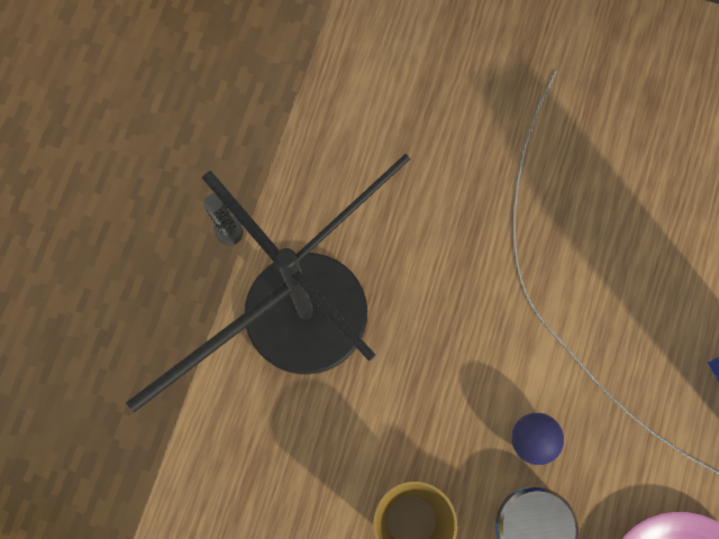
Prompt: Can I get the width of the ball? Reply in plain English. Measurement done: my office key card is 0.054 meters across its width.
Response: I'd estimate 0.054 meters.

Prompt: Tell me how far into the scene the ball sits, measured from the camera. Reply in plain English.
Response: About 0.9 meters.

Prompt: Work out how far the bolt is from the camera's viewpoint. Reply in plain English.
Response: I'd say 0.879 meters.

